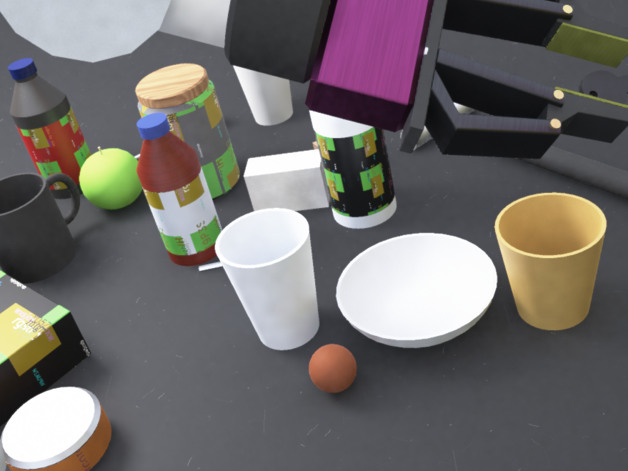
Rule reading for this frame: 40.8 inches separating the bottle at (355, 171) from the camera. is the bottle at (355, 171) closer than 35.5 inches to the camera Nope
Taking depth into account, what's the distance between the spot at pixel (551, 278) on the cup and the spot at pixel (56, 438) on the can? About 20.8 inches
